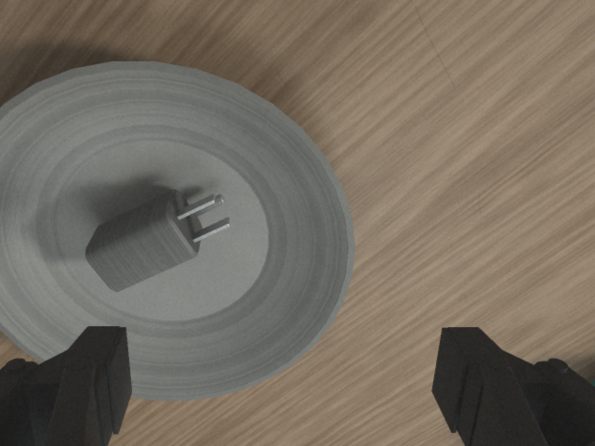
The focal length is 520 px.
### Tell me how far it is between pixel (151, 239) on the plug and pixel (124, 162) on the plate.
4 centimeters

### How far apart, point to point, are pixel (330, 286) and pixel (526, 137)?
11.1 centimeters

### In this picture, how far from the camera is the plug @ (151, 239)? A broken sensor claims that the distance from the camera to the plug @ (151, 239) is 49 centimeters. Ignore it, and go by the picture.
21.4 centimeters

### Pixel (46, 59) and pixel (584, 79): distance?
22.5 centimeters

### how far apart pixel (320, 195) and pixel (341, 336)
10.1 centimeters

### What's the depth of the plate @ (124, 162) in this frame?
22.7 centimeters

